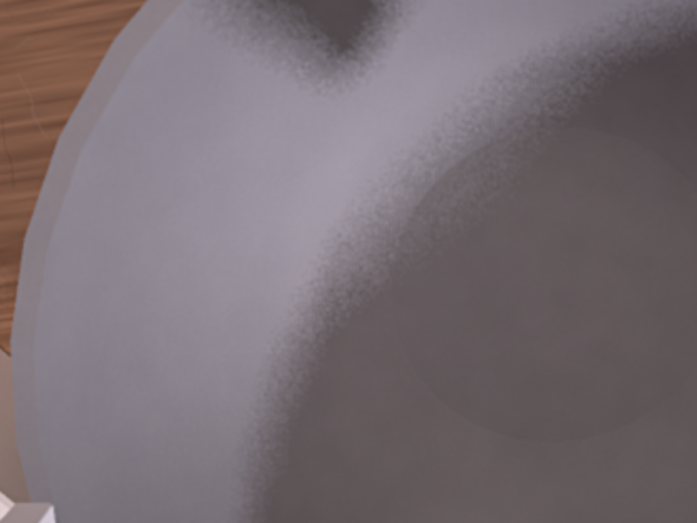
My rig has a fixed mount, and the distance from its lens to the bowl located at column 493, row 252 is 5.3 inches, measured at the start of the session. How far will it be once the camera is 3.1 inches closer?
2.2 inches
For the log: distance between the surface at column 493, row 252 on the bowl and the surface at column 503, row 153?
0.6 inches
